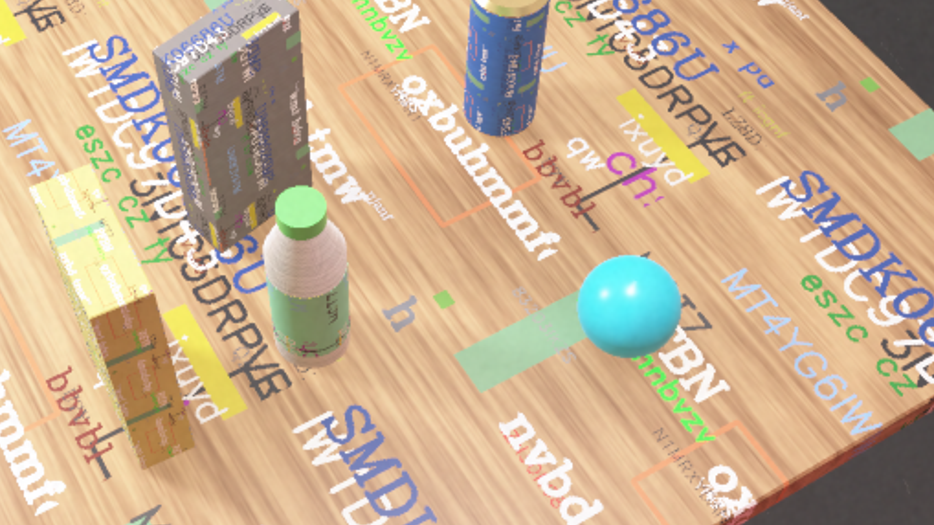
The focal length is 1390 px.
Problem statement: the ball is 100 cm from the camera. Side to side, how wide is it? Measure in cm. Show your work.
Distance = 100.0 cm (given)
Edges: (578, 306), (679, 306)
Apparent size = 679 - 578 = 101 px
True size = distance · apparent size / focal length = 100.0 · 101 / 1390 = 7.3 cm
